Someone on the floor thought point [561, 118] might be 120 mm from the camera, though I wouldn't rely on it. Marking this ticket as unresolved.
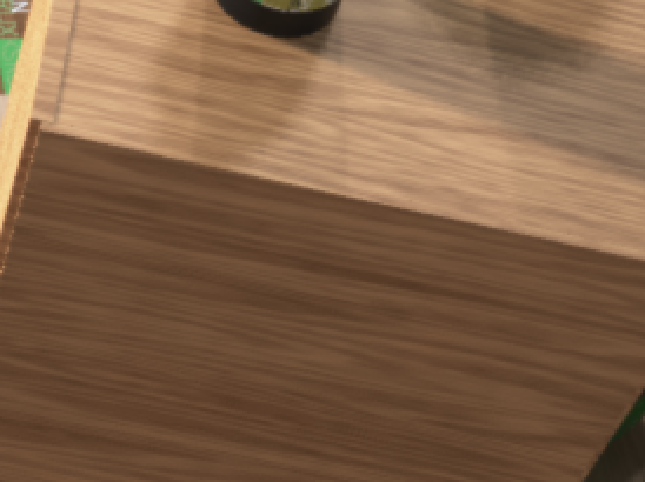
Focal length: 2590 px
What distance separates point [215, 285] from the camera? Estimated at 925 mm.
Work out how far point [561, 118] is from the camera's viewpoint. Close to 920 mm.
